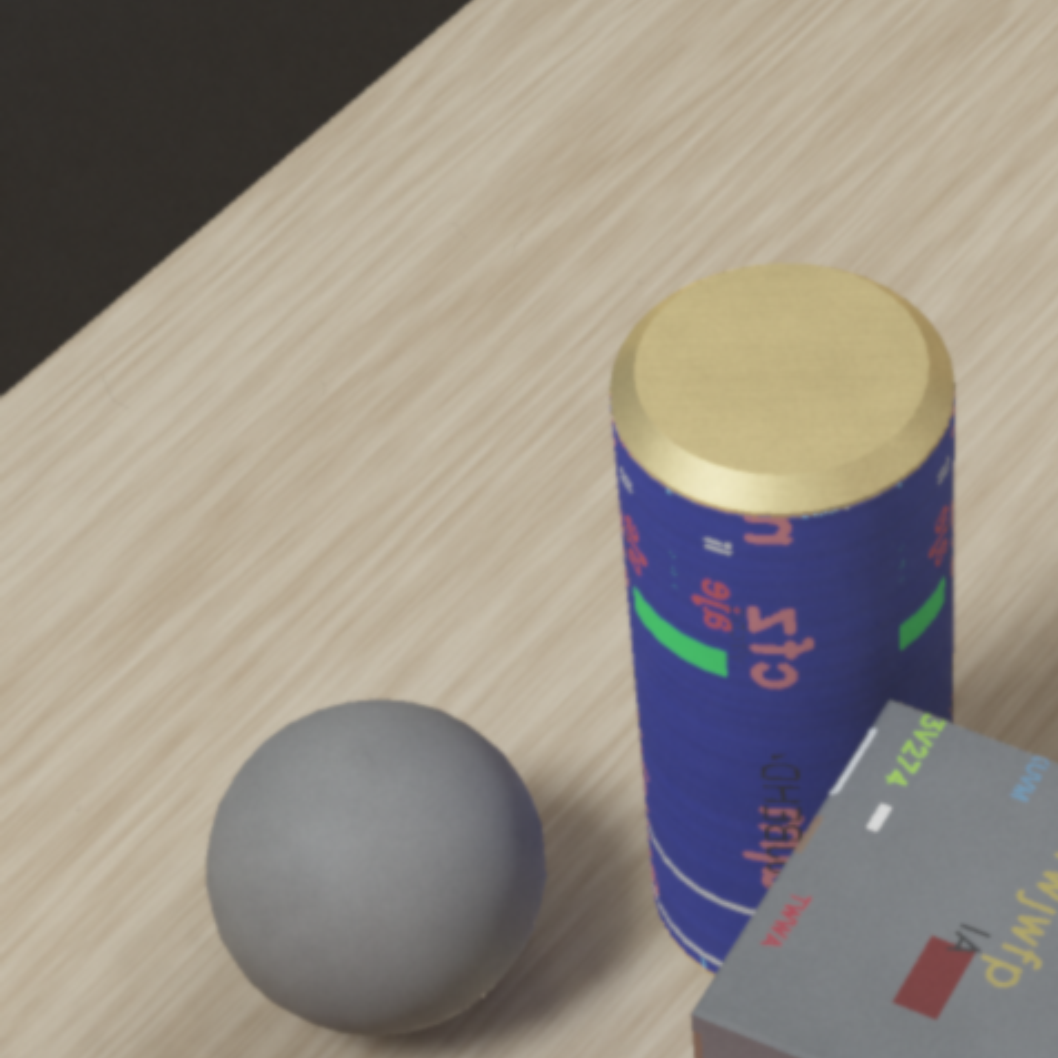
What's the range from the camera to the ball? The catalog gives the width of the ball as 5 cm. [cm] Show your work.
Physical size = 5.0 cm (from the question)
Endpoints: (207, 866), (545, 866)
Apparent size = 545 − 207 = 338 px
Focal length ≈ 4010 px
Depth = focal length × physical size / apparent size = 4010 × 5.0 / 338 = 59.3 cm
